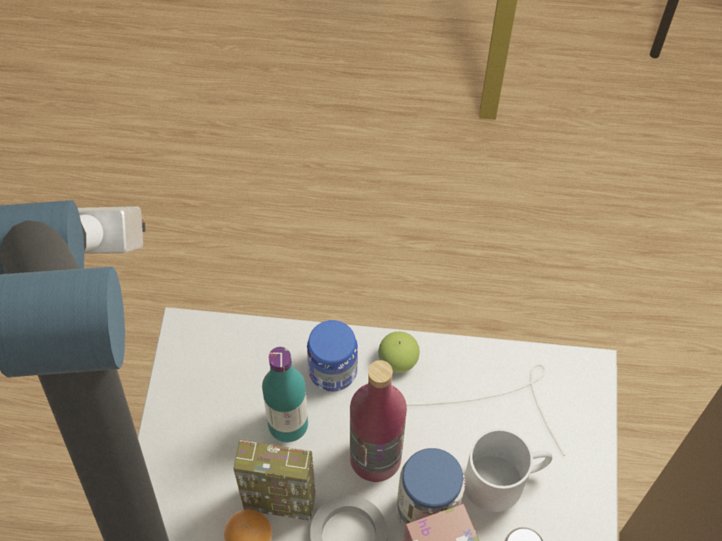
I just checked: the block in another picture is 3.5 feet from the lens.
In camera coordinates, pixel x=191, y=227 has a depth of 9.7 feet.
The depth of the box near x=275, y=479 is 4.9 feet.
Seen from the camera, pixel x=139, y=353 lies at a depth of 9.1 feet.
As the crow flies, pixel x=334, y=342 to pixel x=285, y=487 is 0.8 feet.
